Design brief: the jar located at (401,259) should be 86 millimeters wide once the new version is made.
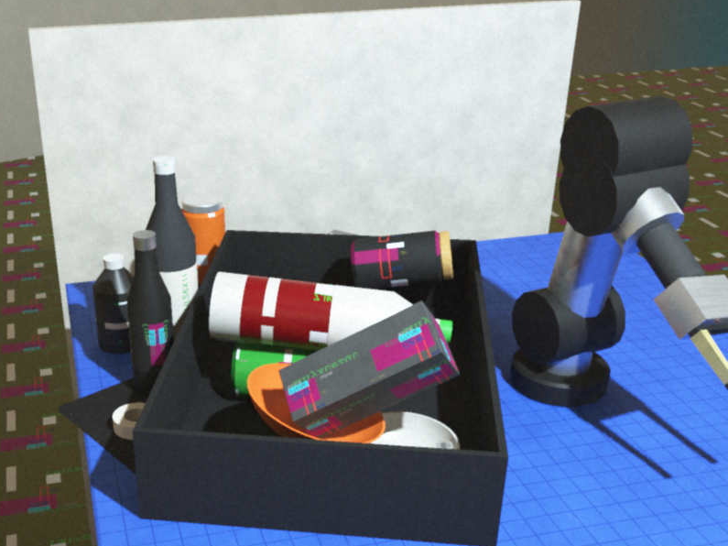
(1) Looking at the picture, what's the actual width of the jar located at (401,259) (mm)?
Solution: Approx. 75 millimeters.
